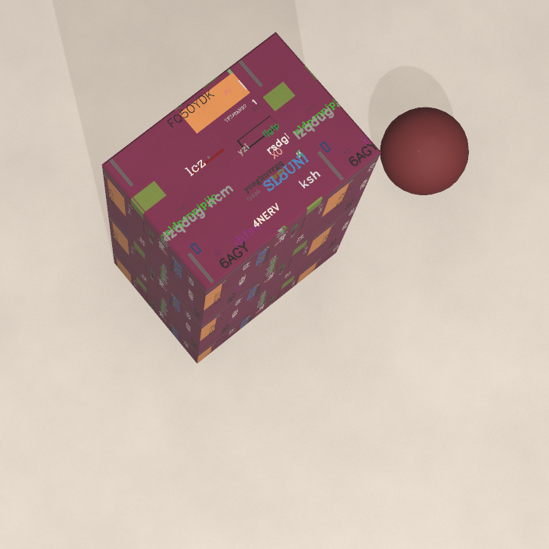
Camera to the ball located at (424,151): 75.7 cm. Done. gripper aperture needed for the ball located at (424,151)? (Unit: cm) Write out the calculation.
Distance = 75.7 cm (from the question)
Opposite edges: (393, 182), (455, 120)
Apparent size = sqrt((455 - 393)**2 + (182 - 120)**2) = 88 px
Focal length ~ 1540 px
Physical size = distance * apparent size / focal length = 75.7 * 88 / 1540 = 4.3 cm
